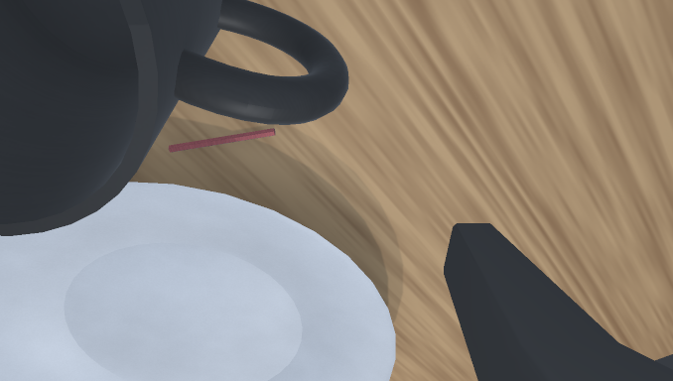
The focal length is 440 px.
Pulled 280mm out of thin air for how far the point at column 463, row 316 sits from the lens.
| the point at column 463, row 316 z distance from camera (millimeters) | 77 |
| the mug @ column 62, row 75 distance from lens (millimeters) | 135 |
